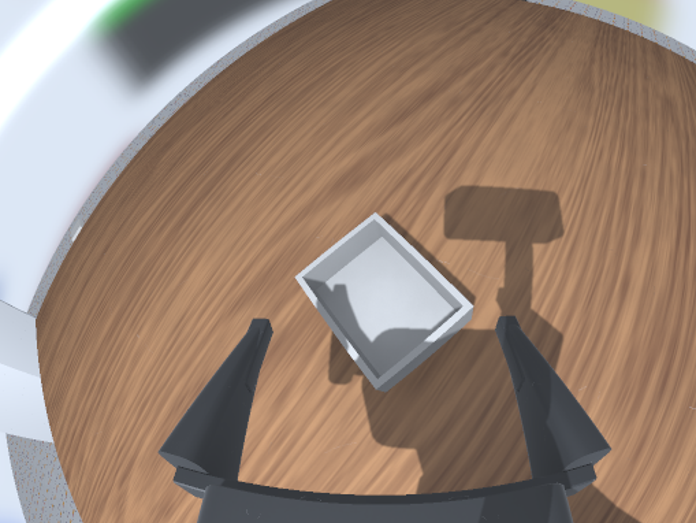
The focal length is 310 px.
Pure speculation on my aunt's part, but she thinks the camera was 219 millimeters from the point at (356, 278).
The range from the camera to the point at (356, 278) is 226 millimeters.
